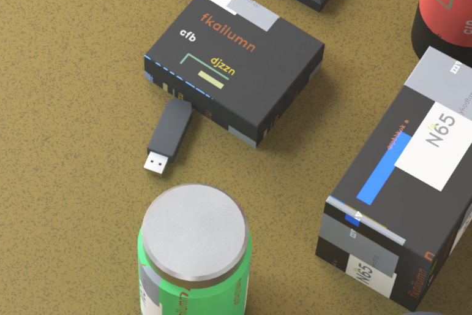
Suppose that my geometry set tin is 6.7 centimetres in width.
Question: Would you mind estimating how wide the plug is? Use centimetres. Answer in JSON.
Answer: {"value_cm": 1.8}

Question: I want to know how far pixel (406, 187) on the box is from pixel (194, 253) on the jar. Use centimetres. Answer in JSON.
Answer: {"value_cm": 13.5}

